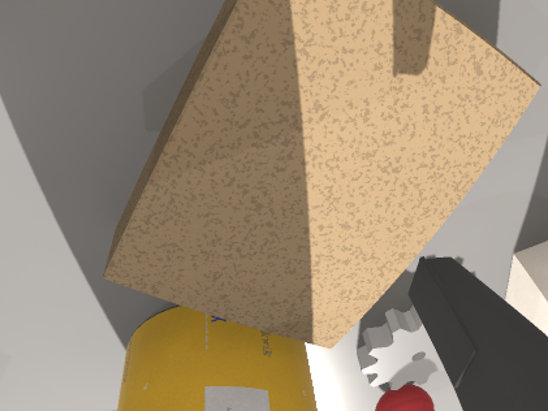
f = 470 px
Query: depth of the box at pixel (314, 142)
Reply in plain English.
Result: I'd estimate 11 centimeters.
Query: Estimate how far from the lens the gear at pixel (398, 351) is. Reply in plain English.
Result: Close to 18.6 centimeters.
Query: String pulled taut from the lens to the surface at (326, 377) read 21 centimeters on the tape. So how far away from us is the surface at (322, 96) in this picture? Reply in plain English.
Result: 10.4 centimeters from the camera.
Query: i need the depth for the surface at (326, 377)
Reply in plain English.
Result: It's 21 centimeters away.
